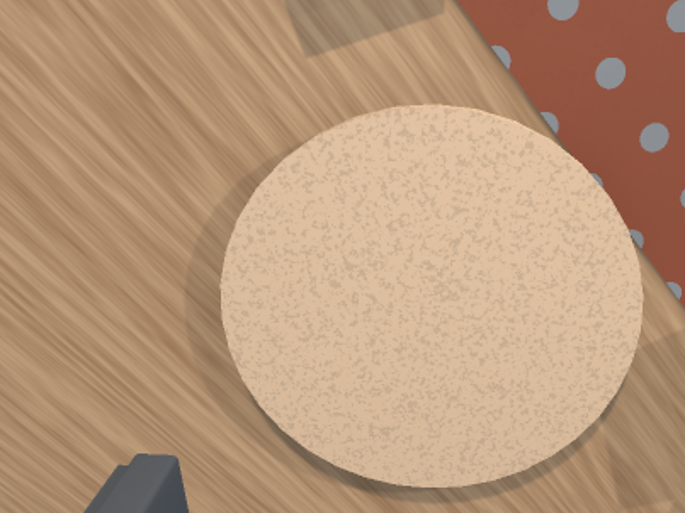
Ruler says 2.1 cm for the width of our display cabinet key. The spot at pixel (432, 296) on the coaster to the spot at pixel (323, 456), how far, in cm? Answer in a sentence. The straight-line distance between the spot at pixel (432, 296) on the coaster and the spot at pixel (323, 456) is 5.1 cm.
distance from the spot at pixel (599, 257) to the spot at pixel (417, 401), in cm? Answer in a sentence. As the crow flies, the spot at pixel (599, 257) to the spot at pixel (417, 401) is 5.3 cm.
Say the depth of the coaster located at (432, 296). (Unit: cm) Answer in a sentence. In camera coordinates, the coaster located at (432, 296) has a depth of 13.6 cm.
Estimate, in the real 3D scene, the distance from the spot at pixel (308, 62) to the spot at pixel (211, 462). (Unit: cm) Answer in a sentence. In the real scene, the spot at pixel (308, 62) and the spot at pixel (211, 462) are separated by 10.2 cm, point to point.
